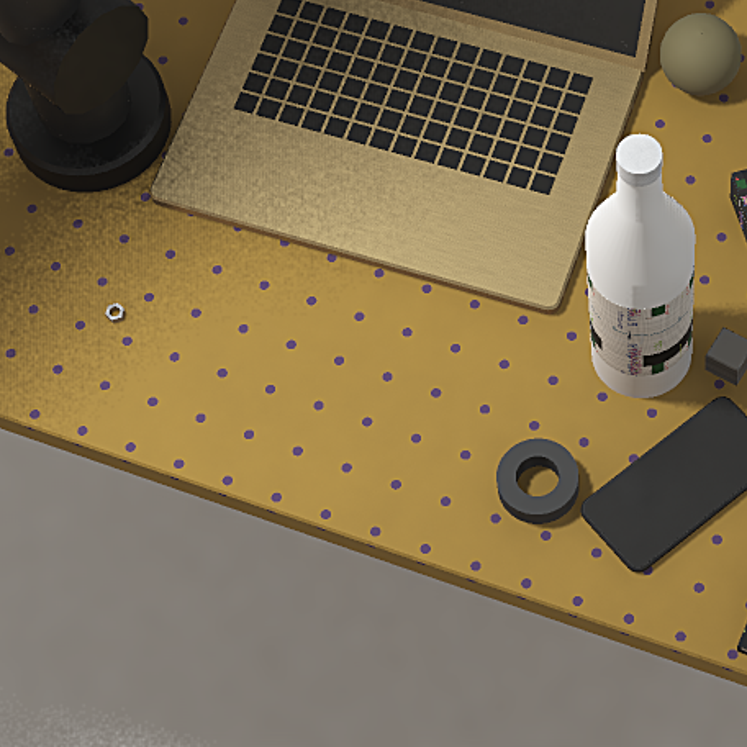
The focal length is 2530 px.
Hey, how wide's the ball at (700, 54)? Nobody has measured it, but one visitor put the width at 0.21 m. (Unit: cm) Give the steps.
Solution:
Distance ≈ 197.4 cm
Edge pixels: (660, 54), (741, 54)
Apparent size = 741 − 660 = 81 px
Physical size = distance × apparent size / focal length = 197.4 × 81 / 2530 = 6.3 cm
